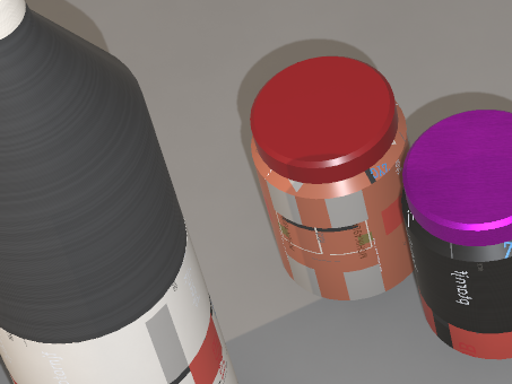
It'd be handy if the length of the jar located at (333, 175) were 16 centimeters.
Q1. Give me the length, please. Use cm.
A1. Roughly 11.5 centimeters.

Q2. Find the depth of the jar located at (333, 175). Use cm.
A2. I'd estimate 102 centimeters.

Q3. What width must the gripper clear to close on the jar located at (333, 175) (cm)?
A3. Probably around 6.3 centimeters.

